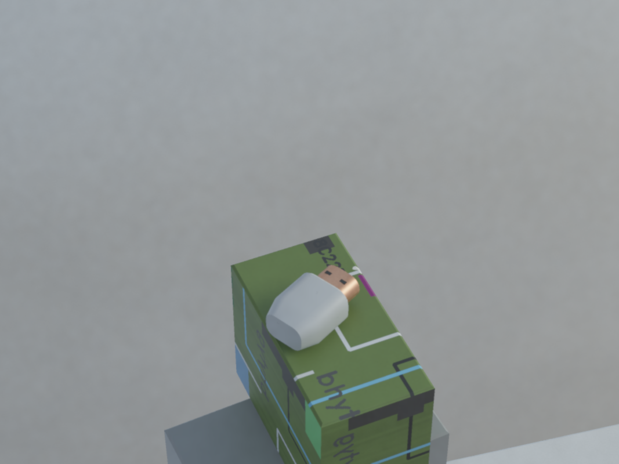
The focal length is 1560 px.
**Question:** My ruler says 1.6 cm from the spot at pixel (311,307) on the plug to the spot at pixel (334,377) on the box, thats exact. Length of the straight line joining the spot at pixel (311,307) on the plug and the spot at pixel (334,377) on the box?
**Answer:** 1.6 cm

